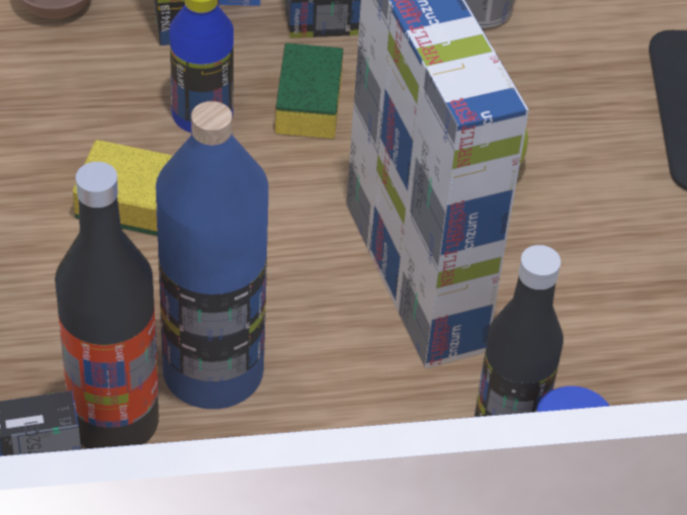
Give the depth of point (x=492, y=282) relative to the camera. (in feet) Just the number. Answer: 5.3
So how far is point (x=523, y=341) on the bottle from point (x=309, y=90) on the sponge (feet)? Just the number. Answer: 1.5
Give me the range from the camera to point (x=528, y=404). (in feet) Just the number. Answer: 5.1
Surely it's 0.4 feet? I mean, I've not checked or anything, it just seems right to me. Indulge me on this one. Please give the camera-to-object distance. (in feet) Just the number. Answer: 5.1
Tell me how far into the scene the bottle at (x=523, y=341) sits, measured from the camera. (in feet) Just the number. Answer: 5
